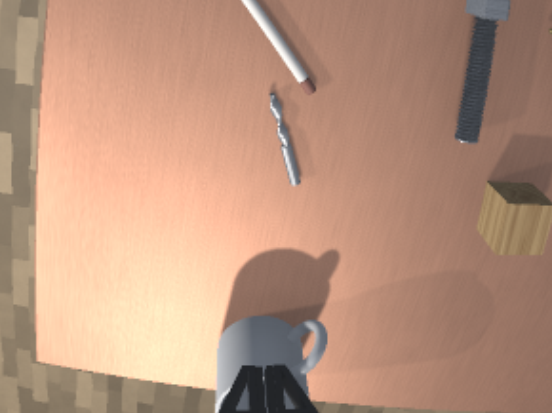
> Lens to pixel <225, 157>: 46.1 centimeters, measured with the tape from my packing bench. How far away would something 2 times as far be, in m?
0.922 metres
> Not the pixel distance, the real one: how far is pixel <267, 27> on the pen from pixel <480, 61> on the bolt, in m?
0.164 metres
